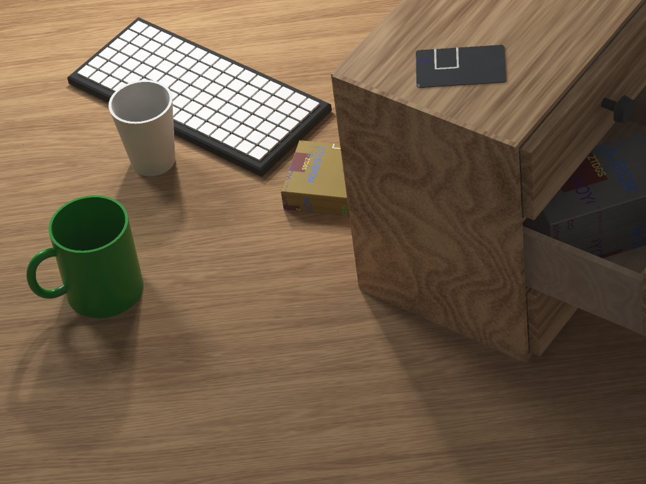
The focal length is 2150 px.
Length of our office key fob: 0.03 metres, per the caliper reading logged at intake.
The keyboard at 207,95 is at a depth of 2.51 metres.
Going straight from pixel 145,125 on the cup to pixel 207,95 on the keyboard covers 0.15 metres.
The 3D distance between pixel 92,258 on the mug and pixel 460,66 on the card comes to 0.45 metres.
